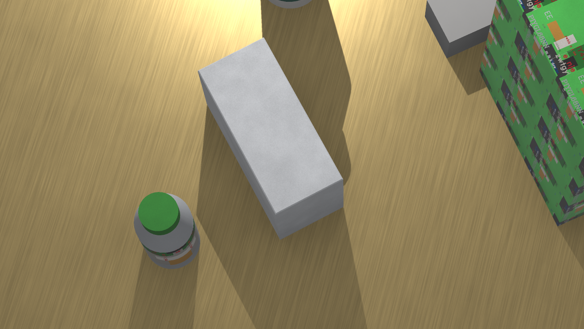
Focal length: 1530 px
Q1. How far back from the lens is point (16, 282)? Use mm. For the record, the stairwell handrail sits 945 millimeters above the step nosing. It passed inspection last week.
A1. About 1222 millimeters.

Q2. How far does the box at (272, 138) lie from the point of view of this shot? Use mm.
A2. About 1162 millimeters.

